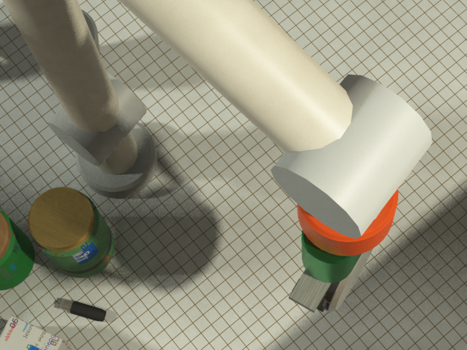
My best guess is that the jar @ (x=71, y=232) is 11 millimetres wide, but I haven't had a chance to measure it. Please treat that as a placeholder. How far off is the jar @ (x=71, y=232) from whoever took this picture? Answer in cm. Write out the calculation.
Physical size ≈ 7.1 cm
Edges: (42, 251), (100, 213)
Size in the image = √((100 - 42)² + (251 - 213)²) = 69 px
Focal length ≈ 1060 px
Distance from the camera = focal length × physical size / size in the image = 1060 × 7.1 / 69 = 109.1 cm
